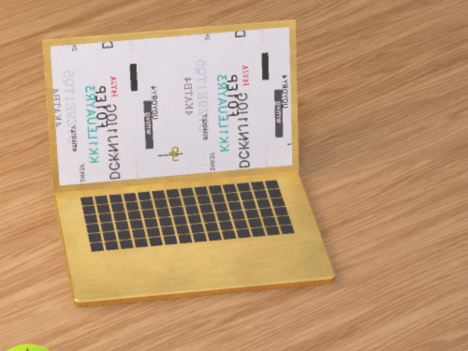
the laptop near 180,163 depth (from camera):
2.4 m.
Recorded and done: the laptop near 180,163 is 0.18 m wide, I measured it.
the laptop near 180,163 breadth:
0.18 m.
